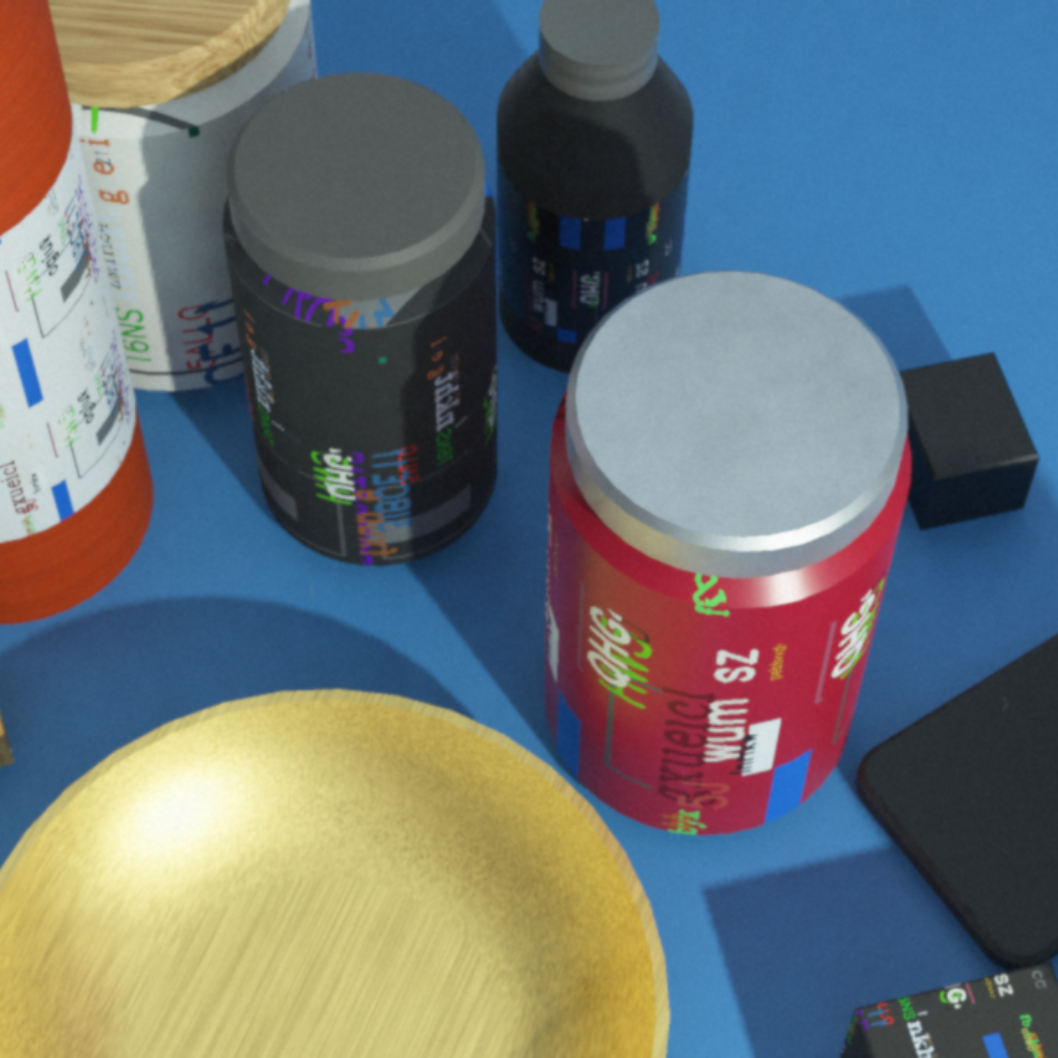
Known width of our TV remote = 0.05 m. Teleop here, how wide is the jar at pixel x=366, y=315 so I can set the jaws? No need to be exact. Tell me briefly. For the jar at pixel x=366, y=315, the width is 0.06 m.
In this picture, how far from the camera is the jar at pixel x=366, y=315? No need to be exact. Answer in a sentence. Along the camera's viewing axis, the jar at pixel x=366, y=315 is 0.58 m out.
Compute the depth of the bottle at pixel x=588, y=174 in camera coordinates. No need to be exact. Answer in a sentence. The camera sees the bottle at pixel x=588, y=174 at a depth of 0.64 m.
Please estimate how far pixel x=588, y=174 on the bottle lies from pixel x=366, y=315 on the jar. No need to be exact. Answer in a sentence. The 3D distance between pixel x=588, y=174 on the bottle and pixel x=366, y=315 on the jar comes to 0.09 m.
